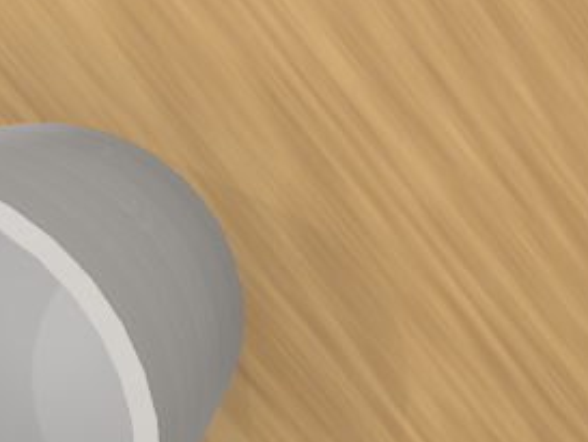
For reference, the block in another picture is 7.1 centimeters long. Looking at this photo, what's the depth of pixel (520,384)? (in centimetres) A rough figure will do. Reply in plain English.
The range from the camera to pixel (520,384) is 20 centimeters.

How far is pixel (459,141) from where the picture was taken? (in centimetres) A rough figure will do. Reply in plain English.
The distance between the lens and pixel (459,141) is 20 centimeters.

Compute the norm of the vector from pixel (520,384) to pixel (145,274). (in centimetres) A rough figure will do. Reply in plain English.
A string stretched from pixel (520,384) to pixel (145,274) would measure 9 centimeters.

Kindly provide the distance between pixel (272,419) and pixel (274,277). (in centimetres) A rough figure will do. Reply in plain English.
As the crow flies, pixel (272,419) to pixel (274,277) is 3 centimeters.

